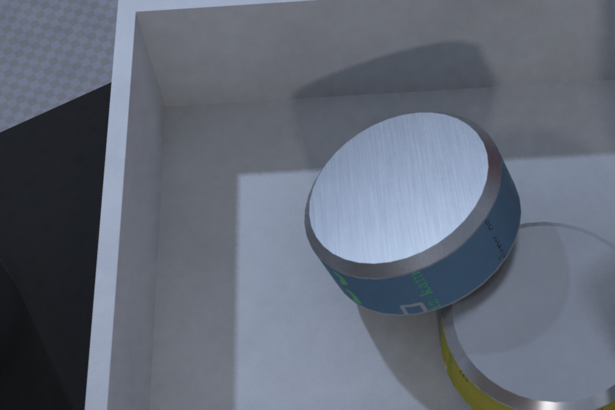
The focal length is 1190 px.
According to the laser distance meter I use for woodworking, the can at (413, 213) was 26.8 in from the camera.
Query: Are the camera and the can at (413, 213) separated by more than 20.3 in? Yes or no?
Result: Yes.
